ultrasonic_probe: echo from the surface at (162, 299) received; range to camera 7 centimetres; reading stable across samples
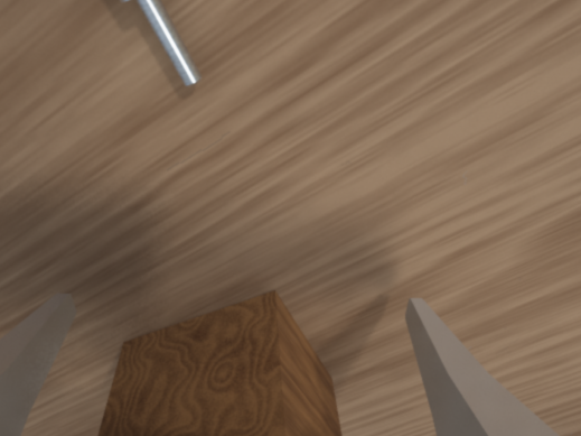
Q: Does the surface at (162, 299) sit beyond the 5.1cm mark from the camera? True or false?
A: True
